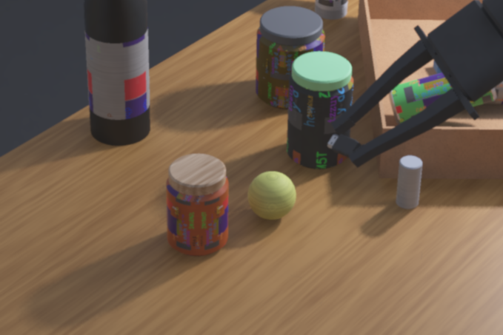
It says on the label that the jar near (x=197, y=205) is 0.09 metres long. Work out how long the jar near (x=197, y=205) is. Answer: You said it's 0.09 metres.
